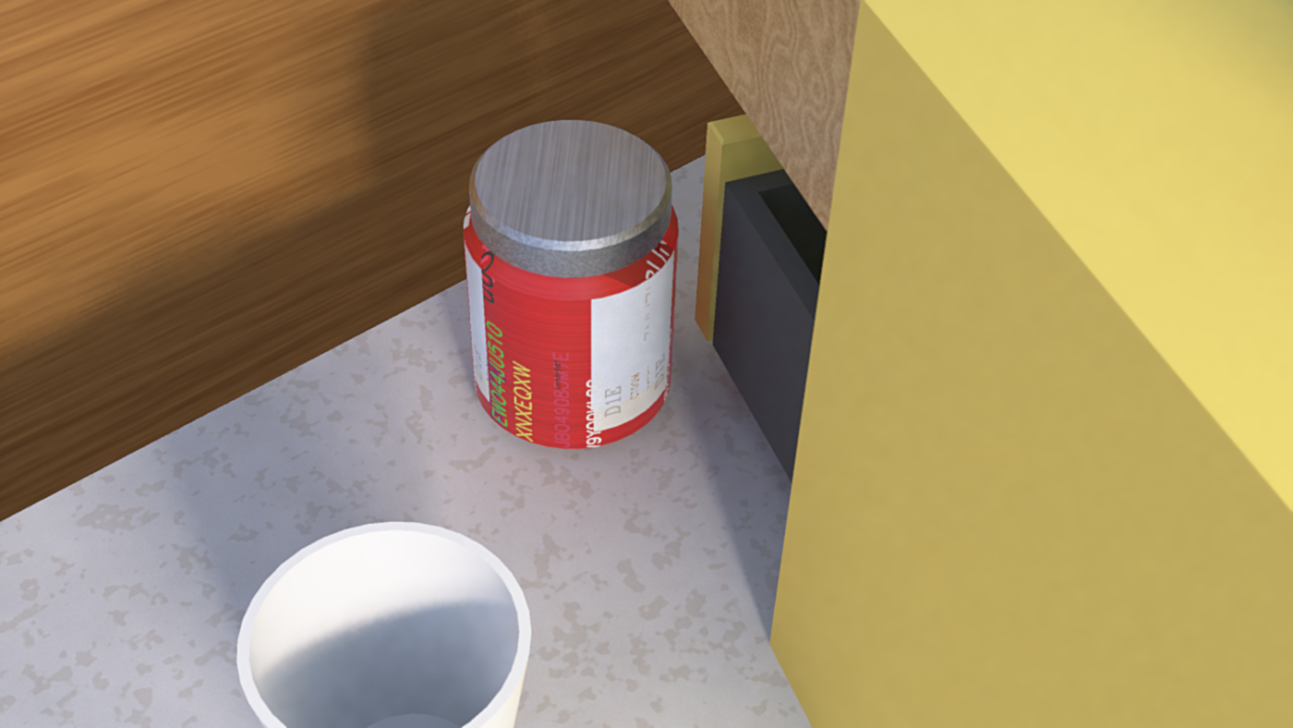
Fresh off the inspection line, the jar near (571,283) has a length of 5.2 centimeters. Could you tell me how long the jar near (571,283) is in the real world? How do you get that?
Physical span = 5.2 cm (given)
There's nothing to calculate: the length is 5.2 cm.
